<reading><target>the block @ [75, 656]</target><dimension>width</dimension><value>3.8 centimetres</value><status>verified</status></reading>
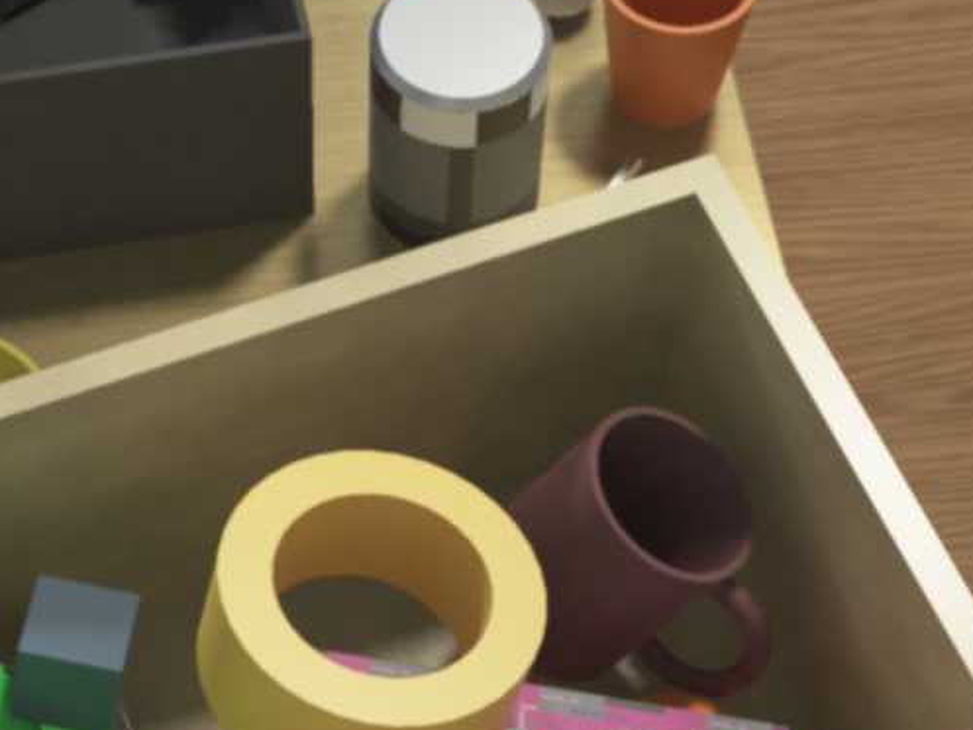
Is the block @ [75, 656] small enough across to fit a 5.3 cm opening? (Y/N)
Y
